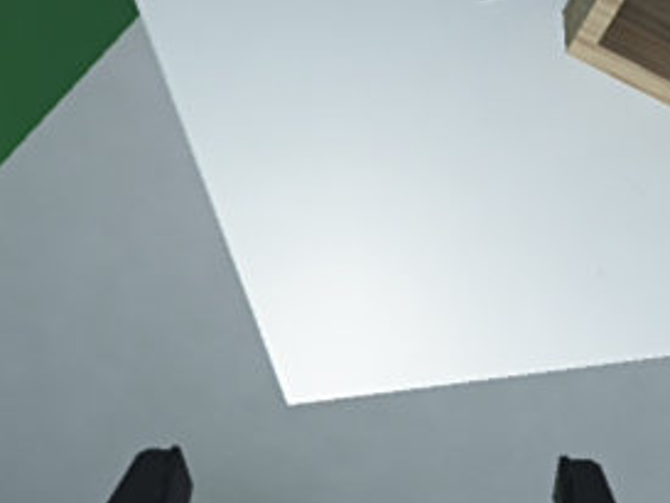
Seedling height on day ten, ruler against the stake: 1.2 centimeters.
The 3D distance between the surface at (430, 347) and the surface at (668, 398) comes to 108.9 centimeters.
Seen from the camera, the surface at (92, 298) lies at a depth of 152.6 centimeters.
